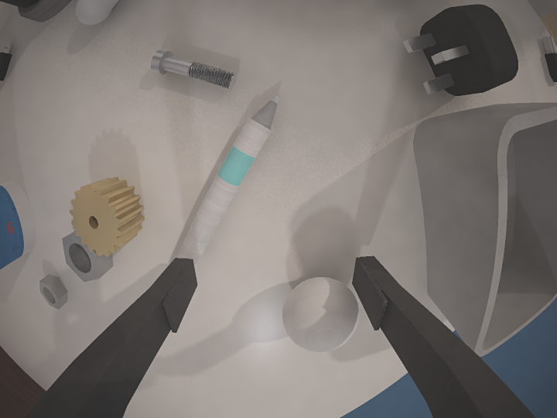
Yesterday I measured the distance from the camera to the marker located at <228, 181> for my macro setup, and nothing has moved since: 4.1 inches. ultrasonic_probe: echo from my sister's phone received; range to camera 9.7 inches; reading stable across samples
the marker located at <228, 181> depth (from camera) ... 4.1 inches.
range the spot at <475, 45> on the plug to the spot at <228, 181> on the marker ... 4.9 inches.
